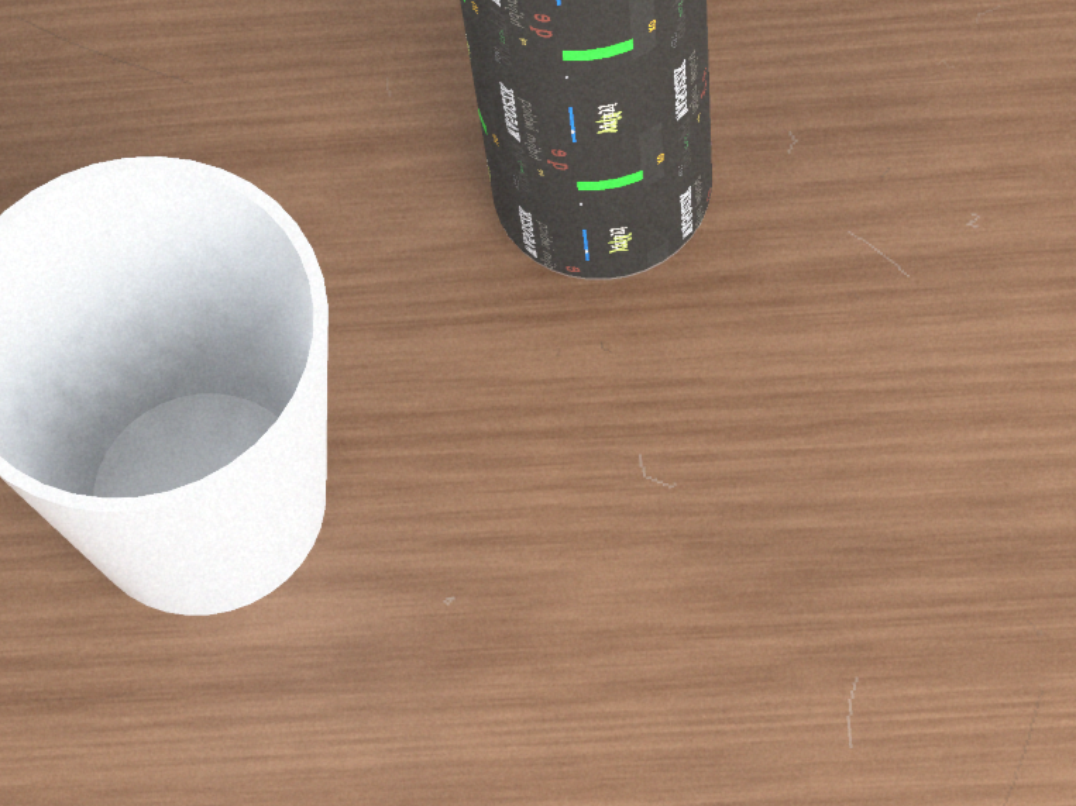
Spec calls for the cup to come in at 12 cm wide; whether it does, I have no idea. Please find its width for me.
About 10.2 cm.

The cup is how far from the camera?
About 70 cm.

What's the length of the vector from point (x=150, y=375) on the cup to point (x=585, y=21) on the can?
About 15.1 cm.

